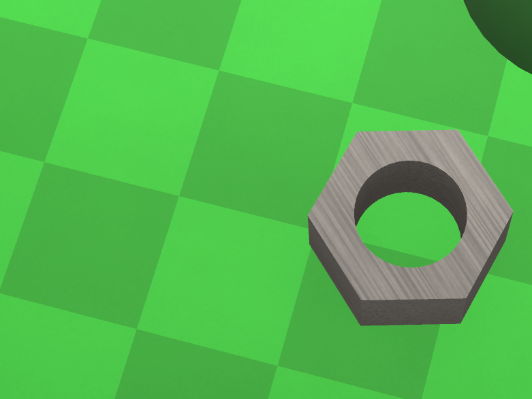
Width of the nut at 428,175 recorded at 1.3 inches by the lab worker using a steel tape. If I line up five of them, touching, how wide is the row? Going by the figure you gave, it's 6.5 inches.
